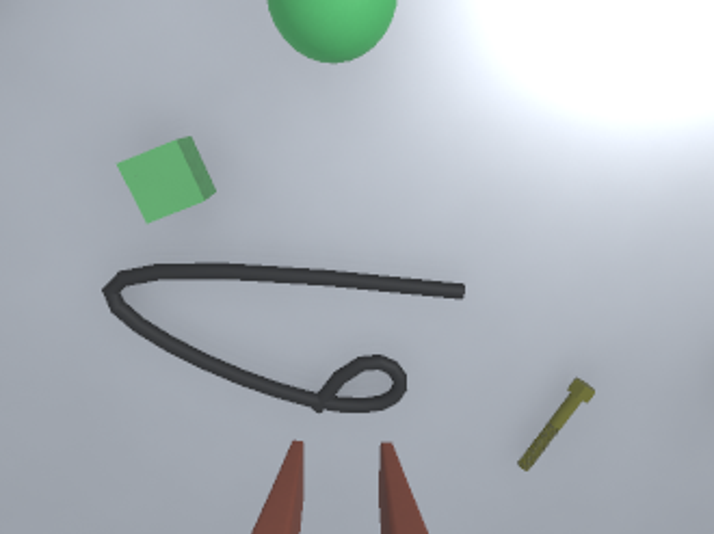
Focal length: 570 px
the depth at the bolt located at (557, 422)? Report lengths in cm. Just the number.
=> 23.8
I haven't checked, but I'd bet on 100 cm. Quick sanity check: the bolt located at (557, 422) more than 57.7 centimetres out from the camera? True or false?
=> false
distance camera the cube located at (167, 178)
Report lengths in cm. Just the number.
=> 18.9
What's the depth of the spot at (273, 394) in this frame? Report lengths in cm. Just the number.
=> 22.9
